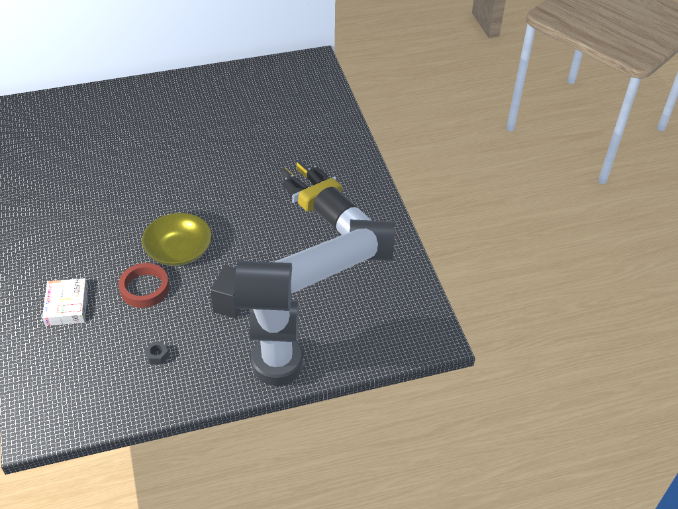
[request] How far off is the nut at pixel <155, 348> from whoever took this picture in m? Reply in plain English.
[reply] The nut at pixel <155, 348> sits about 1.72 metres away.
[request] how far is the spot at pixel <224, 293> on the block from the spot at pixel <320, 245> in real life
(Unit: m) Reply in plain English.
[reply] Estimated: 0.3 metres.
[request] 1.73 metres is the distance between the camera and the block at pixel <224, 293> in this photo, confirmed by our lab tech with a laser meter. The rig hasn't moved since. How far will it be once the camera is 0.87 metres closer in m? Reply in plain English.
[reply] It works out to 0.86 metres.
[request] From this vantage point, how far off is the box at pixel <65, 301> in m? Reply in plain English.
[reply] The camera is 1.77 metres from the box at pixel <65, 301>.
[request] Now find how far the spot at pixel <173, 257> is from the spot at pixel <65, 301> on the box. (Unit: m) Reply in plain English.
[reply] I get 0.24 metres.
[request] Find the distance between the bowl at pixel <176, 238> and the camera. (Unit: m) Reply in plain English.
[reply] The depth is 1.92 metres.
